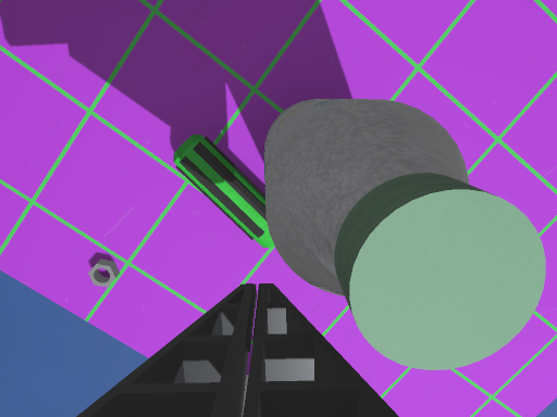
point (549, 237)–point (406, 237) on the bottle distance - 0.219 metres
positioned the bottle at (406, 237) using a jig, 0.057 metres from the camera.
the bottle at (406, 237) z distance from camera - 0.057 metres
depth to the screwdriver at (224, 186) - 0.19 metres
